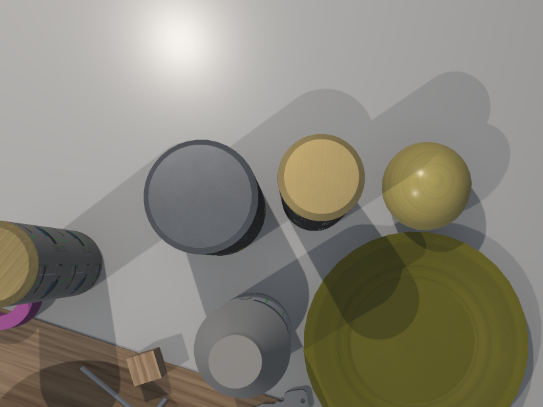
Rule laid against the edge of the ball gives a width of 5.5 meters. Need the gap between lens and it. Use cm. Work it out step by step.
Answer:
5.5 meters can't be right, so I'll go by the picture.
Physical size ≈ 6.4 cm
Endpoints: (382, 186), (471, 186)
Size in pixels = 471 - 382 = 89 px
Focal length ≈ 630 px
Depth = focal length * physical size / size in pixels = 630 * 6.4 / 89 = 45.3 cm
